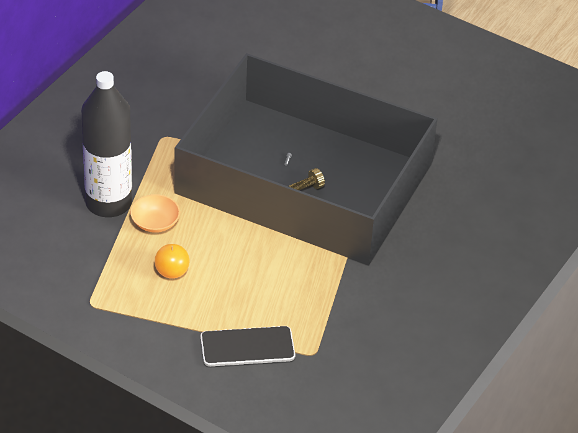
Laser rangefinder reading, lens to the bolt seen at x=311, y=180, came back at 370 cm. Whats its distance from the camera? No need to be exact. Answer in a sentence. The bolt seen at x=311, y=180 has a depth from the camera of 370 cm.
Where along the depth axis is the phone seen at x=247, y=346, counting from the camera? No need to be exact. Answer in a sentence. Measured from the camera, the phone seen at x=247, y=346 is 344 cm away.
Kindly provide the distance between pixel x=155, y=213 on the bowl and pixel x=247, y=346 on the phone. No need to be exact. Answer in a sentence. Taking depth into account, pixel x=155, y=213 on the bowl and pixel x=247, y=346 on the phone are 37 cm apart.
